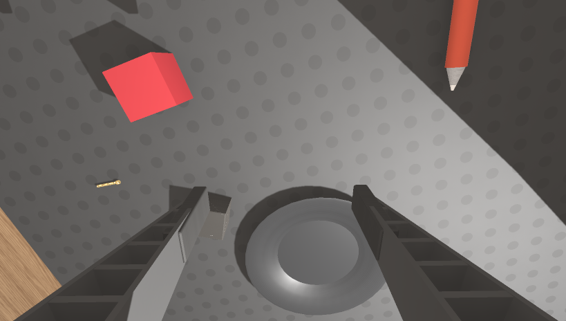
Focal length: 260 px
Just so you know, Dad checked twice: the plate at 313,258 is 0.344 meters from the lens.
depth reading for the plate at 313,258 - 0.344 meters
